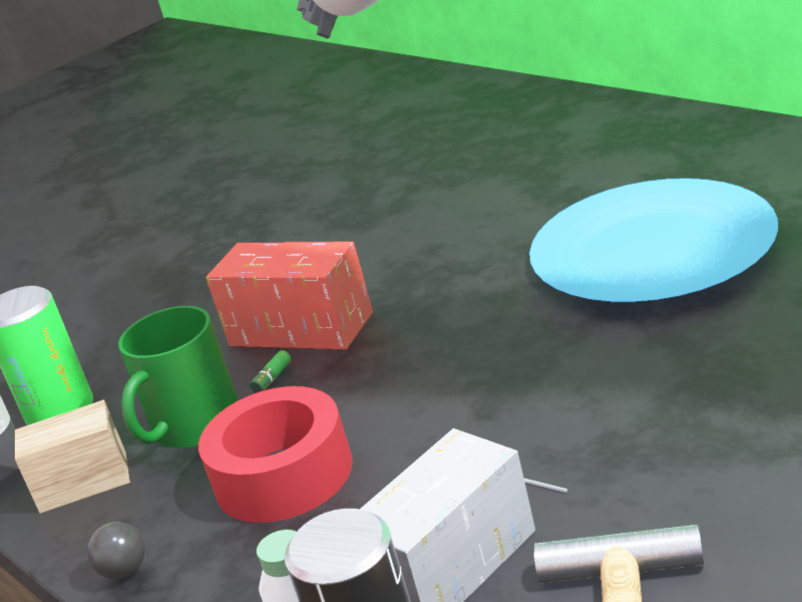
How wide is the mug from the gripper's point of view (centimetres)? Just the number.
9.6
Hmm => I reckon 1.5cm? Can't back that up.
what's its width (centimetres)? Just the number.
9.6
